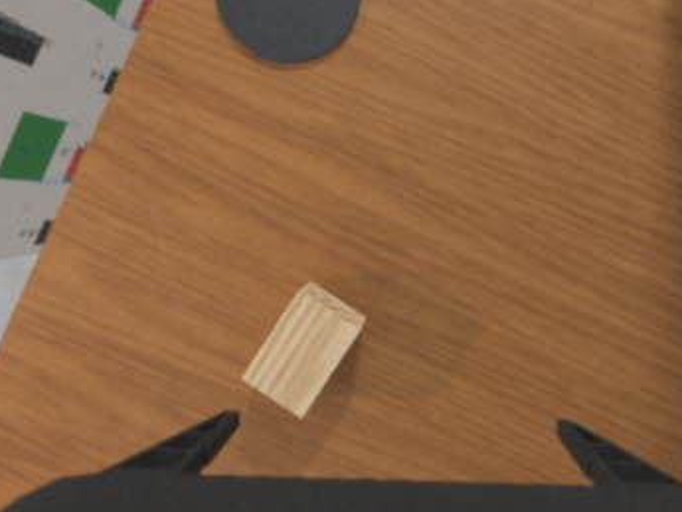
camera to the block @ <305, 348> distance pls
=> About 0.329 meters.
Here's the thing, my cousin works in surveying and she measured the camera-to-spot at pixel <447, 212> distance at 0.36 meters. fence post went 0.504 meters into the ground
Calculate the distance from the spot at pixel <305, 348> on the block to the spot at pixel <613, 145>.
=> About 0.23 meters.
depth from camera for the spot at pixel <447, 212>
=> 0.36 meters.
